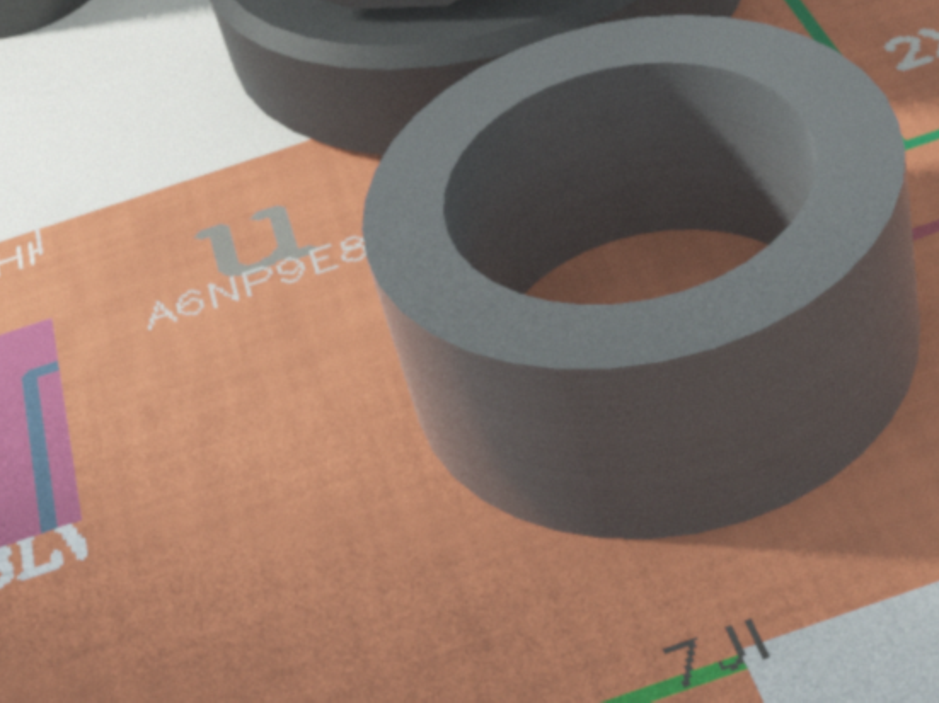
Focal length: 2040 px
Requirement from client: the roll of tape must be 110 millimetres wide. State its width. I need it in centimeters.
10.4 centimetres.

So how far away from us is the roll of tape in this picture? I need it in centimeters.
37.2 centimetres.

